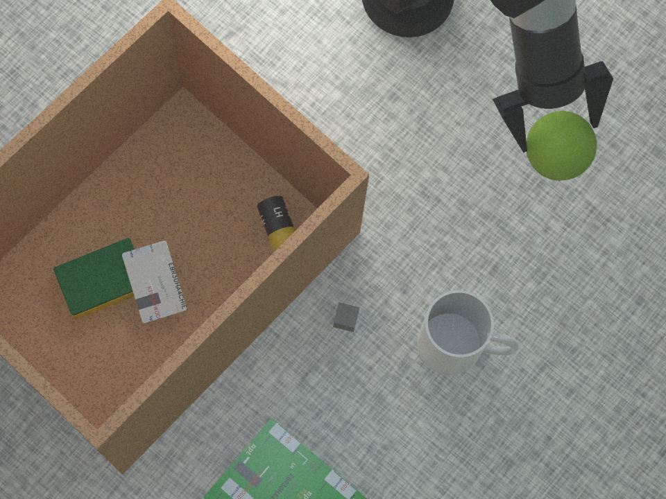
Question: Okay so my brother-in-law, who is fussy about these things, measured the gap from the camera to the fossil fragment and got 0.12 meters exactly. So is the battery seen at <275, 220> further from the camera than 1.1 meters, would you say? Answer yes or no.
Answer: Yes.

